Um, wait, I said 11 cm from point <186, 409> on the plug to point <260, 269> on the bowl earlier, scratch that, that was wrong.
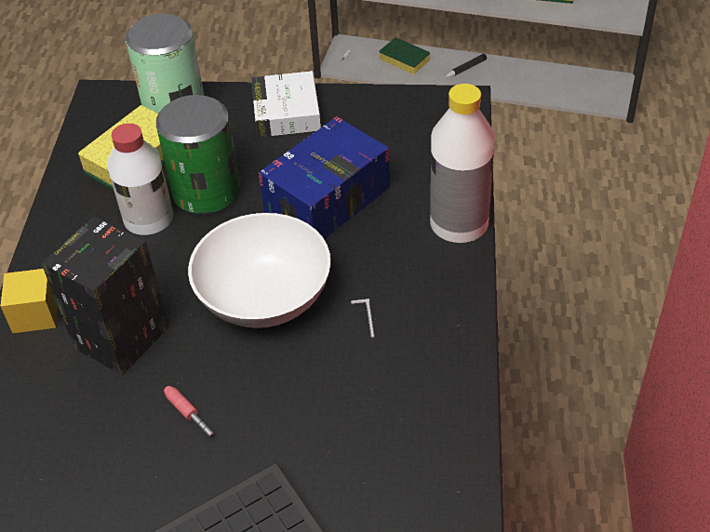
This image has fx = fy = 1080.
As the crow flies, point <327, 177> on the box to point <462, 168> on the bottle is 14.8 cm.
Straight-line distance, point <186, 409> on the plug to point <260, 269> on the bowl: 18.3 cm.
